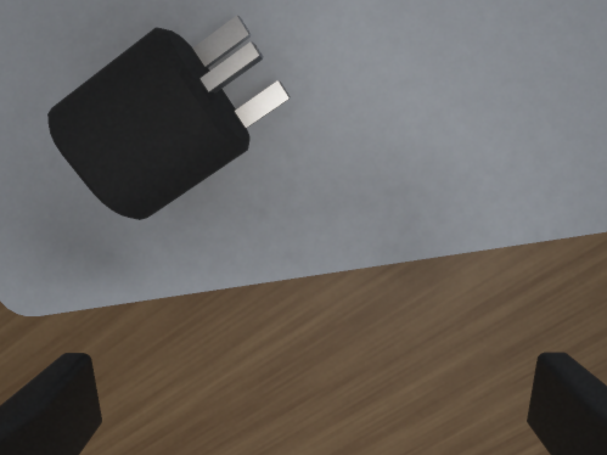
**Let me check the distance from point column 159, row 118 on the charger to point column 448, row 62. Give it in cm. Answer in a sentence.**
The vector from point column 159, row 118 on the charger to point column 448, row 62 has a length of 9.4 centimeters.

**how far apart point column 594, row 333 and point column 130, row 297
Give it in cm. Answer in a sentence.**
Measured point to point, point column 594, row 333 and point column 130, row 297 are 18.5 centimeters apart.

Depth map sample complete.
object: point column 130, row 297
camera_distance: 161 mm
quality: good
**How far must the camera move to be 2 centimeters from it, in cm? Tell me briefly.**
It works out to 14.1 centimeters.

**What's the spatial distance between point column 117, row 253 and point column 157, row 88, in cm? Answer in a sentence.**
In the real scene, point column 117, row 253 and point column 157, row 88 are separated by 7.6 centimeters, point to point.

